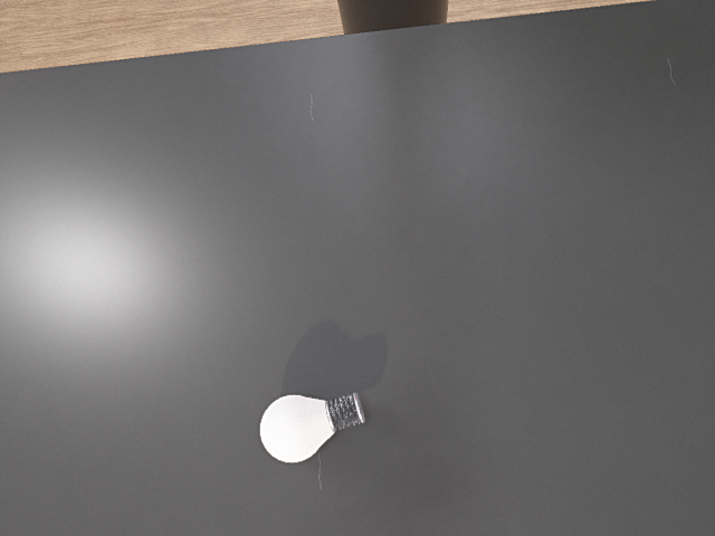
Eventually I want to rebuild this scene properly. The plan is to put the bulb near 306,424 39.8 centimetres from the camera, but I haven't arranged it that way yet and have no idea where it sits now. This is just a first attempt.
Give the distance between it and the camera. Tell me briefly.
Estimated at 22.5 centimetres.
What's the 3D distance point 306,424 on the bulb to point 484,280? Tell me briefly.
I'd say 10.6 centimetres.
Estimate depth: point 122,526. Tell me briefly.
It's roughly 24.7 centimetres from the lens.
